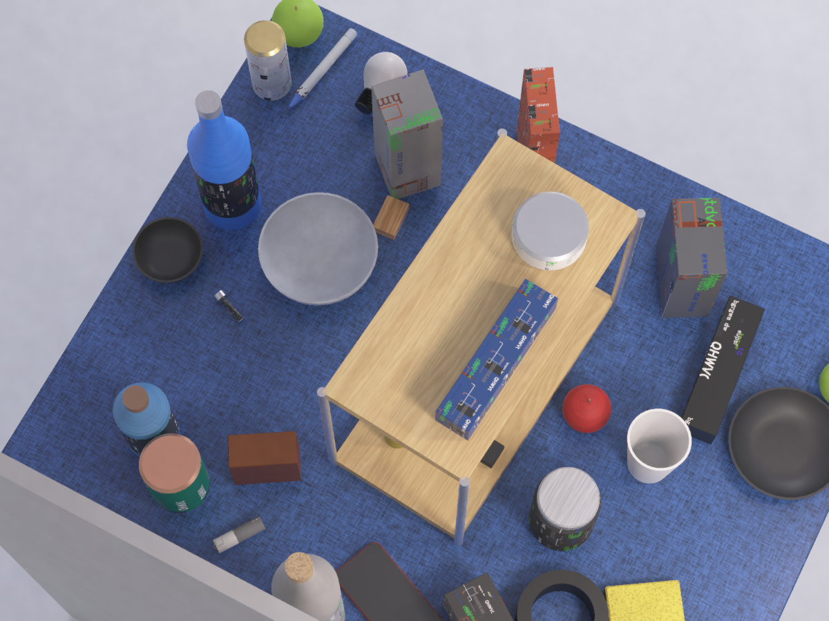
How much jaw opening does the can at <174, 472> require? 0.2 feet
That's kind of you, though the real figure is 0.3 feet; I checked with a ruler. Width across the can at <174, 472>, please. 0.3 feet
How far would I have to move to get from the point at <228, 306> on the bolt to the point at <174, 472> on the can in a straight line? 1.1 feet
